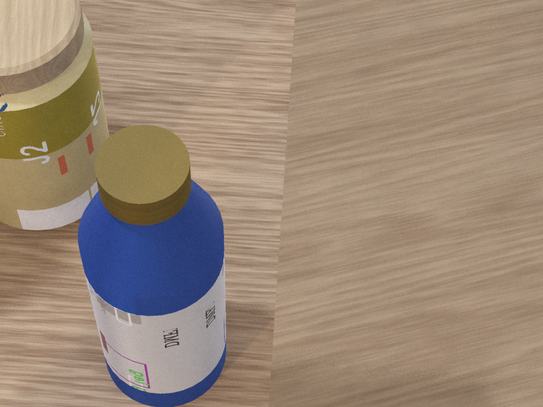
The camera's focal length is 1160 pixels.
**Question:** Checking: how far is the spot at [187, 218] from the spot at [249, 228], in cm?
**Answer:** around 14 cm

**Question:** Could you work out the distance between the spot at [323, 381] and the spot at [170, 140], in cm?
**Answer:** around 93.3 cm

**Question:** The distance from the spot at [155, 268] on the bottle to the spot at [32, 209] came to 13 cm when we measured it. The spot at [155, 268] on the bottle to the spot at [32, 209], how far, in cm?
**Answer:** 13 cm

